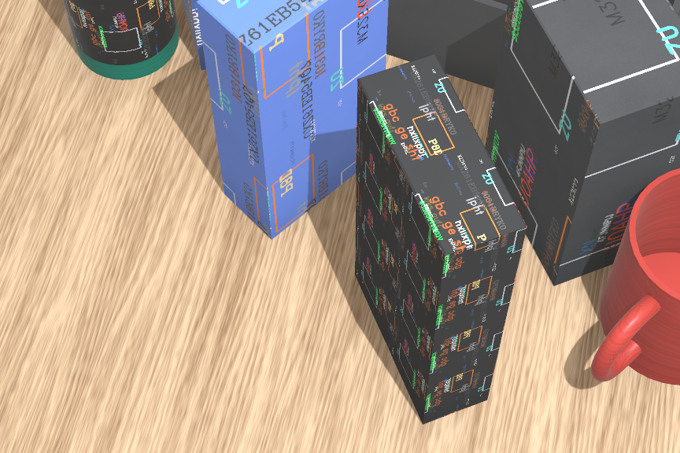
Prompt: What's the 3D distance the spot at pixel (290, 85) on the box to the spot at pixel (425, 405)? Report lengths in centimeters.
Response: Around 17.5 centimetres.

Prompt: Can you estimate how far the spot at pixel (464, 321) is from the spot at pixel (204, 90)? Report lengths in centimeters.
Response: Around 27.4 centimetres.

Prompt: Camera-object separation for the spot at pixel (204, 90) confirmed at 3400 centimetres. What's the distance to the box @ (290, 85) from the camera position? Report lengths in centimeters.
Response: Around 67.9 centimetres.

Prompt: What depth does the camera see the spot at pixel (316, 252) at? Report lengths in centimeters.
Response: Around 78.2 centimetres.

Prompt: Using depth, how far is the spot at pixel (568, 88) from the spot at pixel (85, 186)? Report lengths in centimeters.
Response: Around 29.7 centimetres.

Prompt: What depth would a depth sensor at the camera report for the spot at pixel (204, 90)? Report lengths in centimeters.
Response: About 83.7 centimetres, going by the photo. Is 3400 centimetres a typo?

